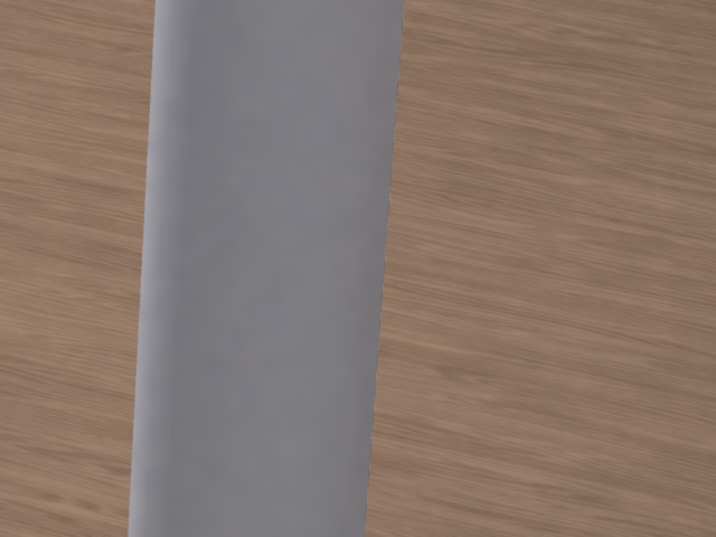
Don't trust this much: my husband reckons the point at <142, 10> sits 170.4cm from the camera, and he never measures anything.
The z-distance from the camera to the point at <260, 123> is 61.9cm.
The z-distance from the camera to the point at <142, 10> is 299.1cm.
